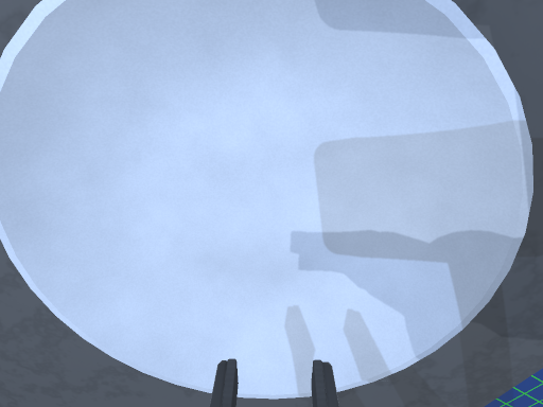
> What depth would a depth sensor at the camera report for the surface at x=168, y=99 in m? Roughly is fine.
about 0.13m
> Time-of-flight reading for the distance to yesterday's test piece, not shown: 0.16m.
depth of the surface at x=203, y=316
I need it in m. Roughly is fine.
about 0.18m
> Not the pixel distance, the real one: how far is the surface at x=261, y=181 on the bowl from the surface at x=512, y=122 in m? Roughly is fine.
about 0.09m
